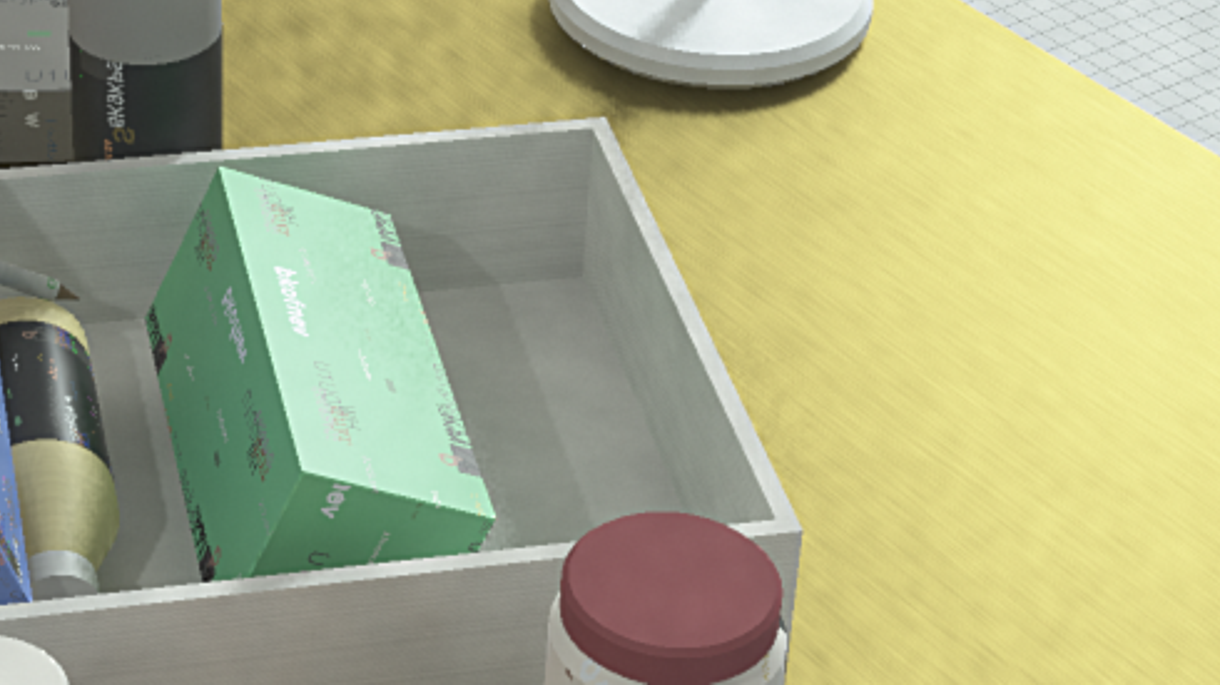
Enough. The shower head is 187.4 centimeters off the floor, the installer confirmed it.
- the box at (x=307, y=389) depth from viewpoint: 105.4 centimeters
